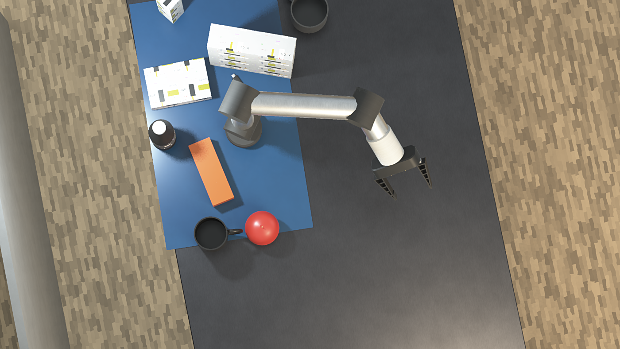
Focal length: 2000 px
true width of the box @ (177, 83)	10 cm
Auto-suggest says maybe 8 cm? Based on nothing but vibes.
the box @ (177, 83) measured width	10 cm
